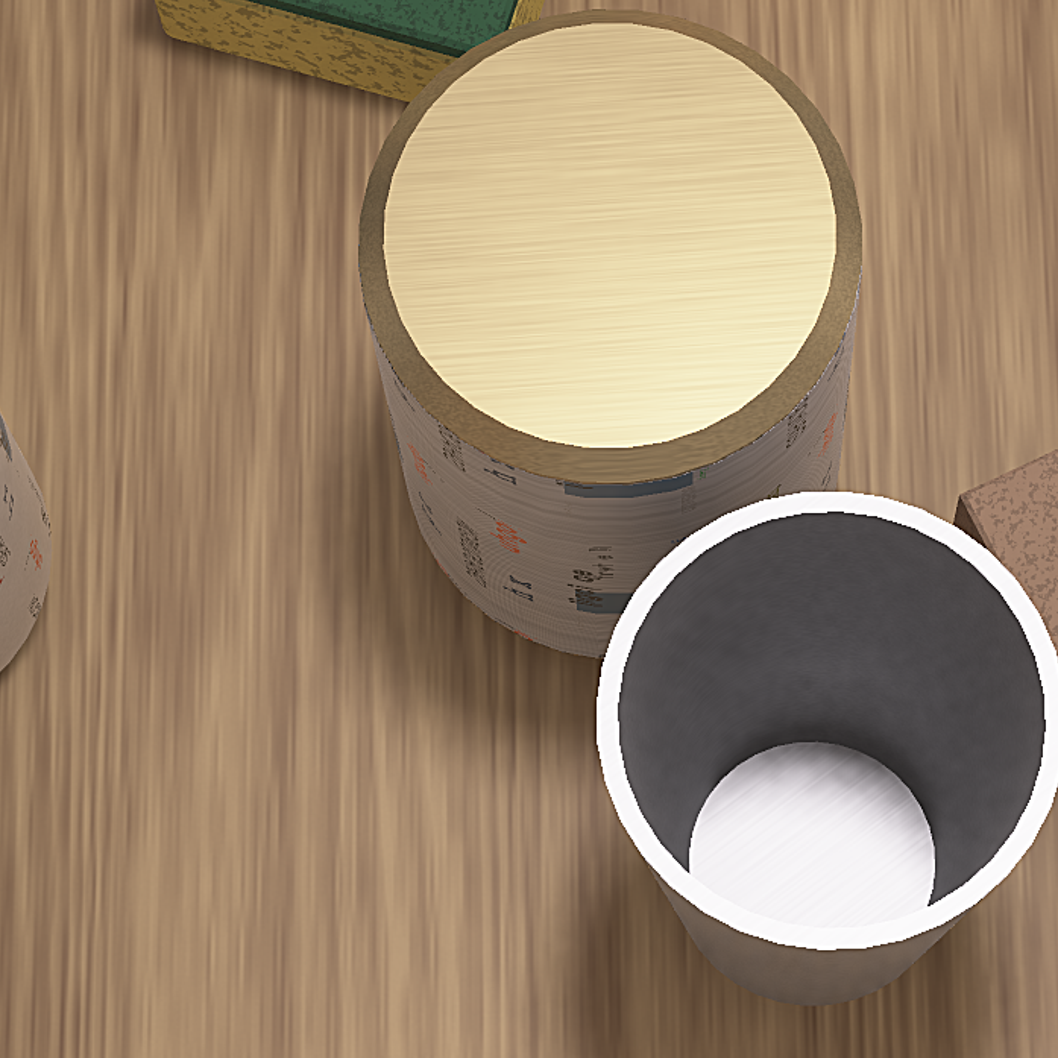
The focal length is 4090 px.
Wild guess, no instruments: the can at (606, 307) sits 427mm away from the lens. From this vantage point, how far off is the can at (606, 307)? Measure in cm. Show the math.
Real span ≈ 7.1 cm
Opposite edges: (383, 382), (861, 270)
Span in pixels = √((861 - 383)² + (382 - 270)²) = 491 px
Distance from the camera = focal length · real span / span in pixels = 4090 · 7.1 / 491 = 59.1 cm
